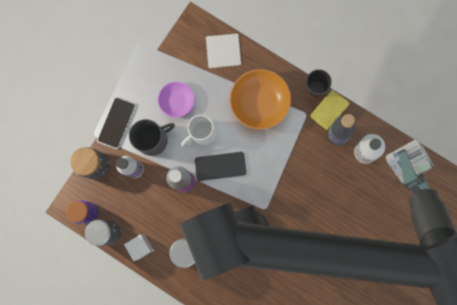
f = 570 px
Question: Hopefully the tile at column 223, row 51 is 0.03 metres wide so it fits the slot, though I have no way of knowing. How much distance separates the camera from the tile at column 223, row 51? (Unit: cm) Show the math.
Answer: Real span ≈ 9.3 cm
Opposite edges: (207, 52), (239, 49)
Apparent span = √((239 − 207)² + (52 − 49)²) = 32 px
Depth = focal length × real span / apparent span = 570 × 9.3 / 32 = 165.7 cm
